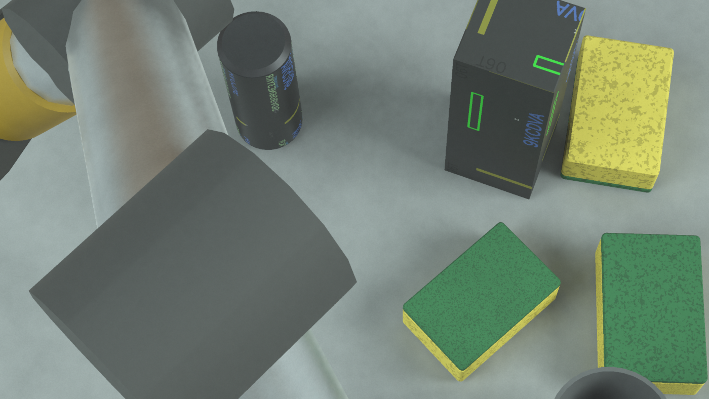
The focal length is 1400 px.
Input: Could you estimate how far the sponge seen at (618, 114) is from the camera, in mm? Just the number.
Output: 1064
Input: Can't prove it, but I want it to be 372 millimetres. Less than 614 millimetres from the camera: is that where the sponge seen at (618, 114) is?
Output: nope
